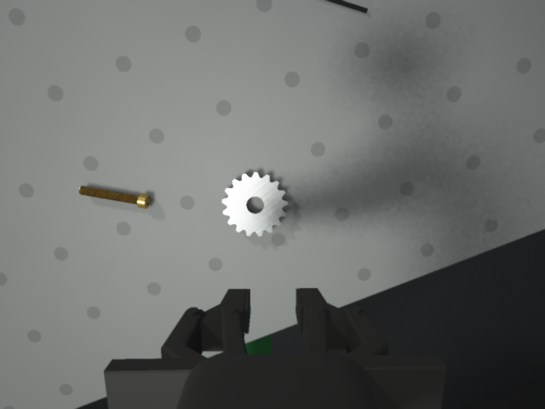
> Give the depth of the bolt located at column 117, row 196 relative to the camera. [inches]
9.6 inches
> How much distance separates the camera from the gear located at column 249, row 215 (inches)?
9.6 inches
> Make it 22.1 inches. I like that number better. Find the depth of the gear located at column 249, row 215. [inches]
9.6 inches
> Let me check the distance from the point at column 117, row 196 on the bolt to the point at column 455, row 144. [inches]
11.1 inches
